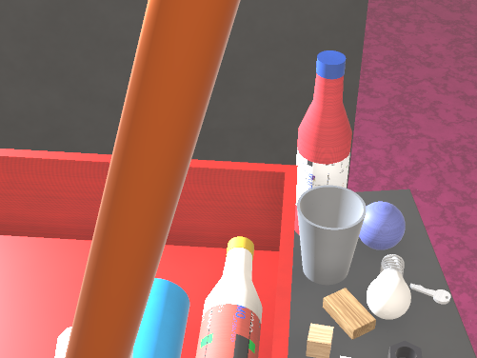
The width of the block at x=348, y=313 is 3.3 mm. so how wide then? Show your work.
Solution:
3.3 mm can't be right, so I'll go by the picture.
Distance ≈ 87.2 cm
Opposite edges: (338, 323), (360, 303)
Apparent size = √((360 − 338)² + (323 − 303)²) = 30 px
Focal length ≈ 820 px
Physical size = distance × apparent size ÷ focal length = 87.2 × 30 ÷ 820 = 3.2 cm
